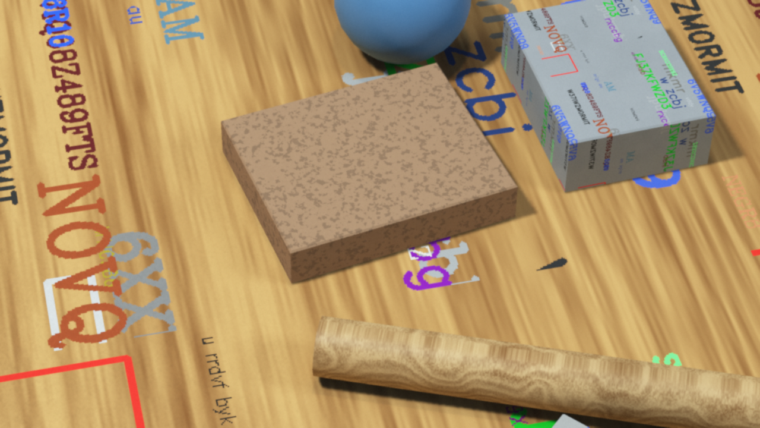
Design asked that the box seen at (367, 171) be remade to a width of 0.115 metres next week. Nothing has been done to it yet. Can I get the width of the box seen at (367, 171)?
0.107 metres

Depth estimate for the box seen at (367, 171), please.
0.877 metres

